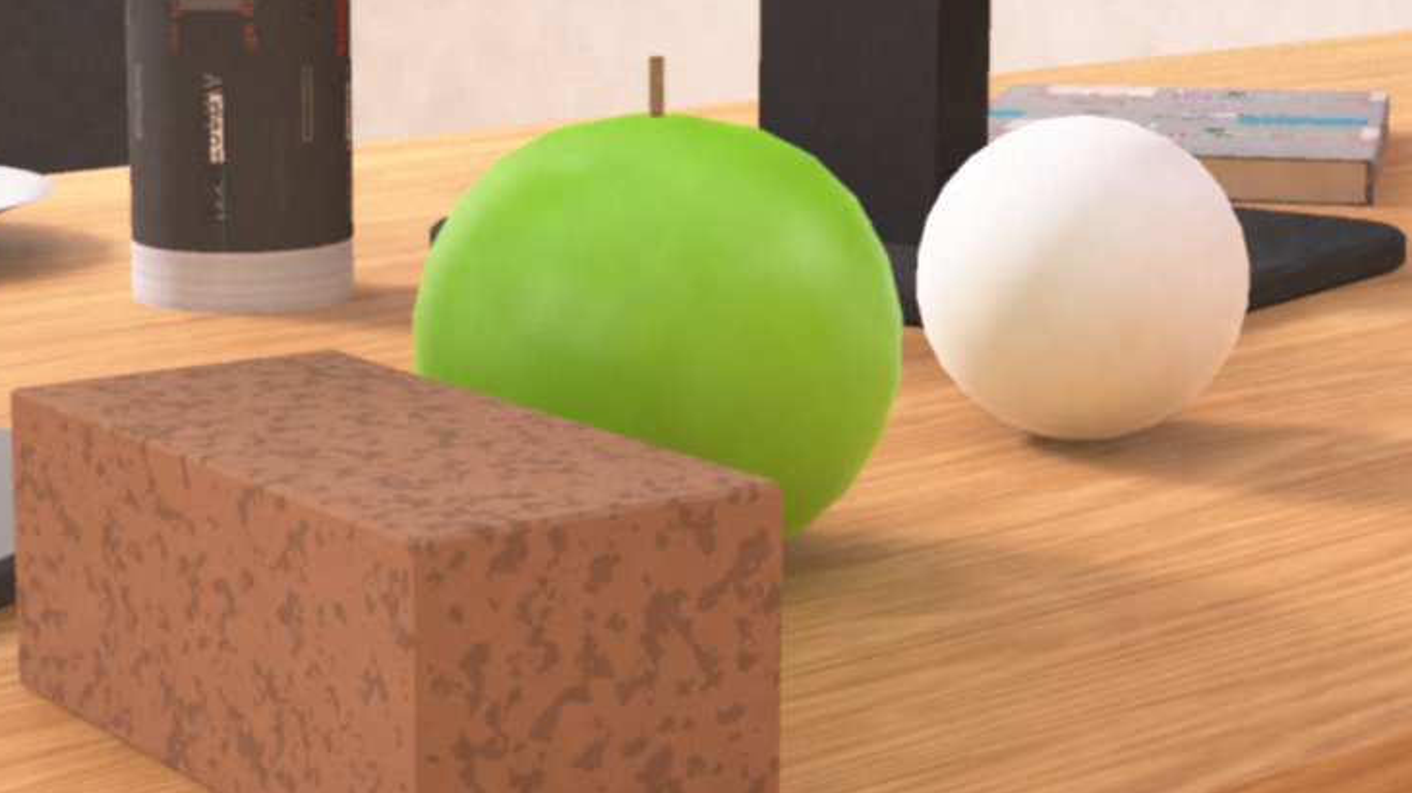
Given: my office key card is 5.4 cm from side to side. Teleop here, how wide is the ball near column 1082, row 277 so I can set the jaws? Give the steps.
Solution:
Depth ≈ 64.1 cm
Opposite edges: (918, 271), (1247, 285)
Span in the image = √((1247 - 918)² + (285 - 271)²) = 329 px
Focal length ≈ 3280 px
Physical span = depth · span in the image / focal length = 64.1 · 329 / 3280 = 6.4 cm
